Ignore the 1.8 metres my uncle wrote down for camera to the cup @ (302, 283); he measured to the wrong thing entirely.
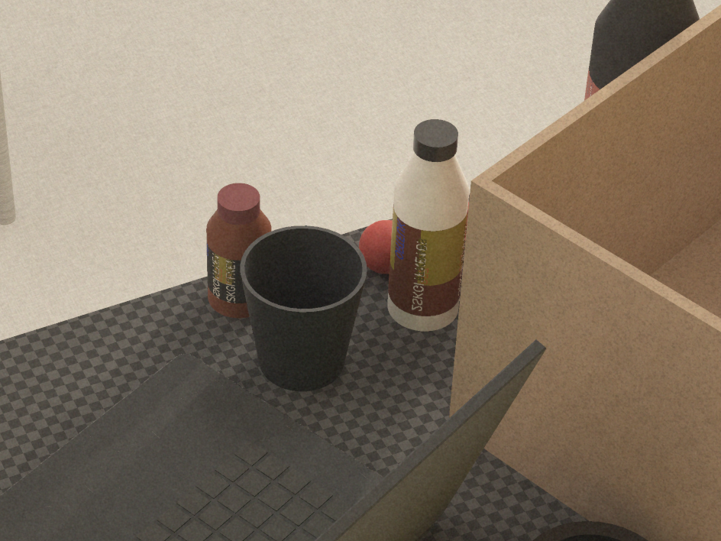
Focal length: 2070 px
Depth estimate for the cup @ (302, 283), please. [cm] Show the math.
Actual size ≈ 11.3 cm
Opposite edges: (274, 383), (314, 226)
Apparent size = sqrt((314 - 274)^2 + (383 - 226)^2) = 162 px
Distance = focal length * actual size / apparent size = 2070 * 11.3 / 162 = 144.4 cm
